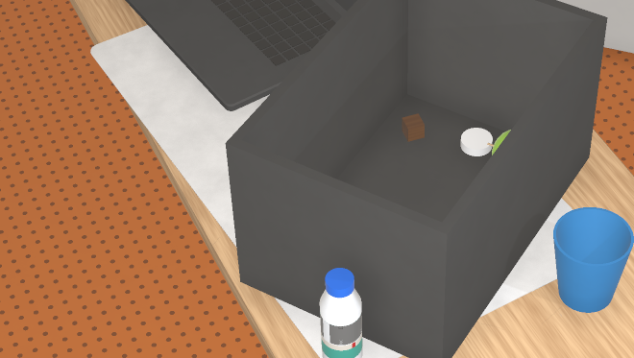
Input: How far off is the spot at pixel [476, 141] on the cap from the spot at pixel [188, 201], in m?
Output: 0.36 metres
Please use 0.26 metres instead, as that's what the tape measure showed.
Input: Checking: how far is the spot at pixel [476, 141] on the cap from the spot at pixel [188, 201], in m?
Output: 0.26 metres
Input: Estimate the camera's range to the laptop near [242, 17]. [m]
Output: 1.49 metres
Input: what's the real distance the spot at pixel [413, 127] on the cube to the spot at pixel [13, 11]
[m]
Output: 1.04 metres
